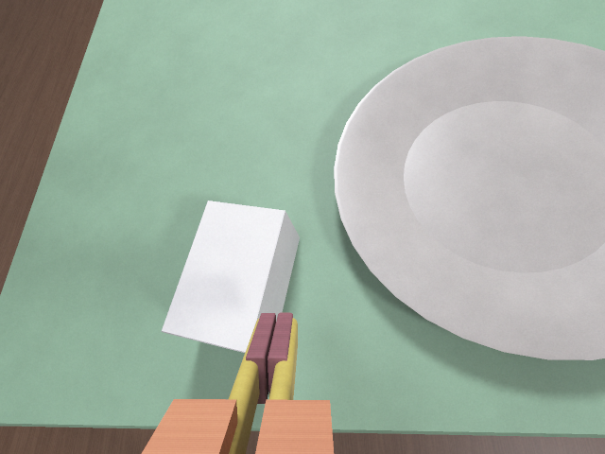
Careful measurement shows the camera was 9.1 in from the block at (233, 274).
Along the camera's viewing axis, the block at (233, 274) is 9.1 in out.
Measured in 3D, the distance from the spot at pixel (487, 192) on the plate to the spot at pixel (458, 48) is 6 in.
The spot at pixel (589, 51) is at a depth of 11.4 in.
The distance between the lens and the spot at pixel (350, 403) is 9.4 in.
